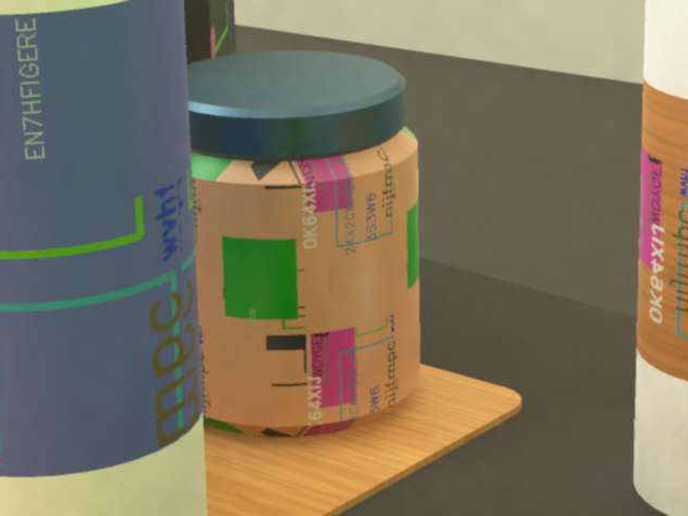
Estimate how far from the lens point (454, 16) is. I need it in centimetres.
~394.2 cm

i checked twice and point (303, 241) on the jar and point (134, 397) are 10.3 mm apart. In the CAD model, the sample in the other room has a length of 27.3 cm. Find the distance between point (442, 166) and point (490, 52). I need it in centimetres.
~67.9 cm

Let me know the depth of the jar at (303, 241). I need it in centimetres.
~58.5 cm

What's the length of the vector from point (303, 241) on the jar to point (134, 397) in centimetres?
10.3 mm can't be right. It looks like about 10.3 cm.

